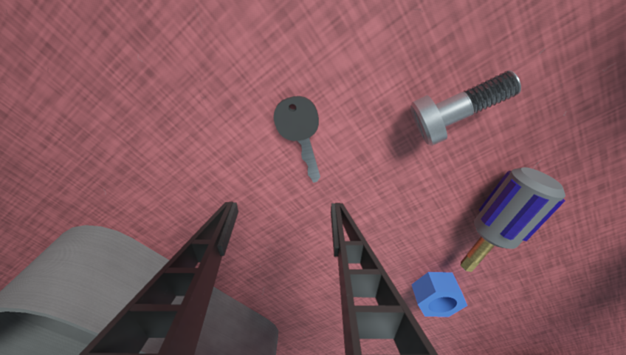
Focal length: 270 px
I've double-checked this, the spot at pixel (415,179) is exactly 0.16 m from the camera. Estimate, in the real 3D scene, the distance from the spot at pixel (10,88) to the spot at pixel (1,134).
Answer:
0.032 m
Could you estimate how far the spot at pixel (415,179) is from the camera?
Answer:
0.16 m
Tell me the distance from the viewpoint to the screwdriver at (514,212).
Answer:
0.143 m
